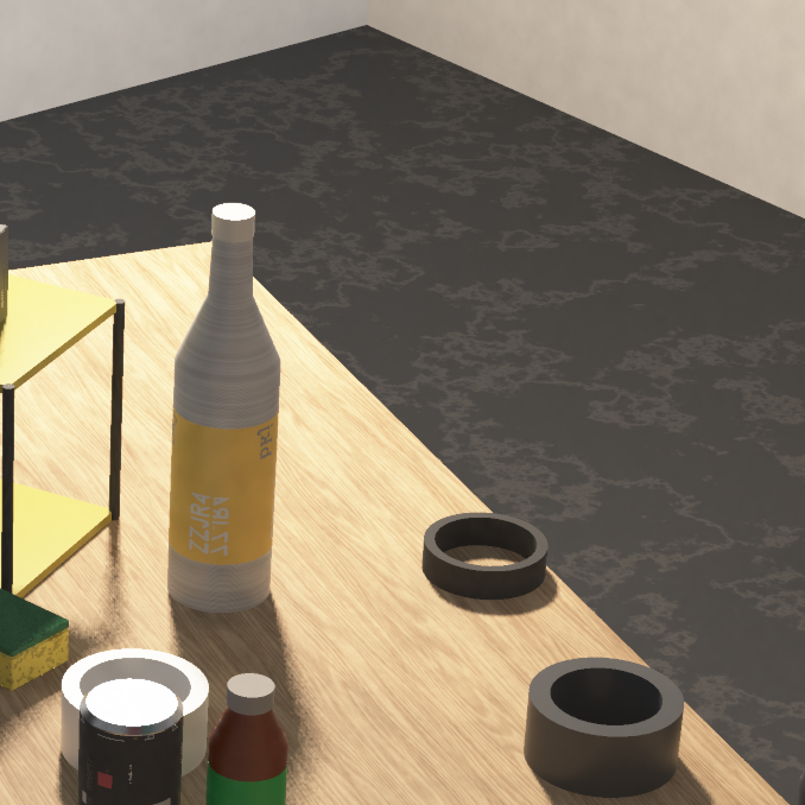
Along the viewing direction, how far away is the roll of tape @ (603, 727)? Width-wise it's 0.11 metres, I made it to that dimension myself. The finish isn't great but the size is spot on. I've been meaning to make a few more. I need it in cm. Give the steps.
True size ~ 11.0 cm (as stated)
Edges: (526, 720), (679, 734)
Size in pixels = sqrt((679 - 526)**2 + (734 - 720)**2) = 154 px
Focal length ~ 3640 px
Distance = focal length * true size / size in pixels = 3640 * 11.0 / 154 = 260.0 cm
